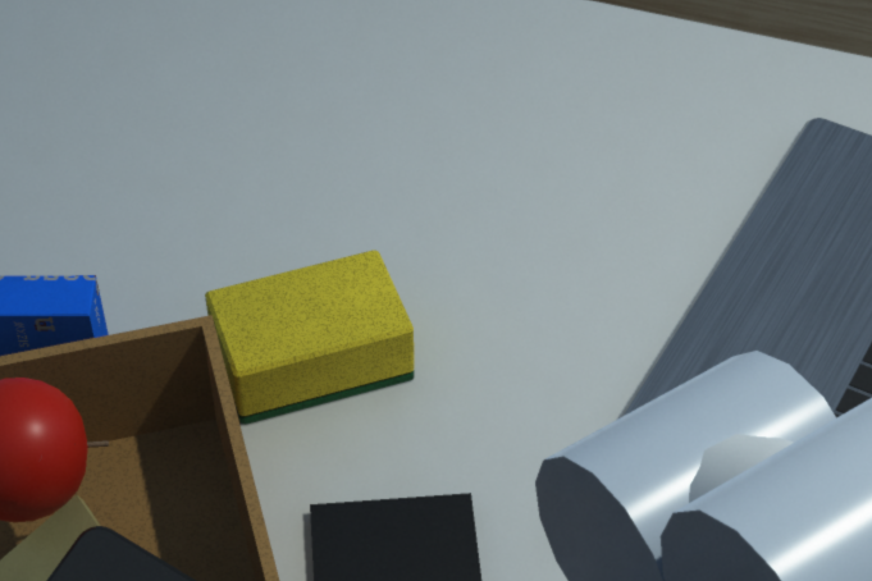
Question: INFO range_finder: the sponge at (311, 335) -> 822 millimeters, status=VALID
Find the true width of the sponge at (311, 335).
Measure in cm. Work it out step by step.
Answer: Distance from the camera ≈ 82.2 cm (from the question)
Opposite edges: (223, 358), (405, 310)
Size in the image = sqrt((405 - 223)^2 + (358 - 310)^2) = 188 px
Focal length ≈ 1830 px
True size = distance from the camera * size in the image / focal length = 82.2 * 188 / 1830 = 8.4 cm
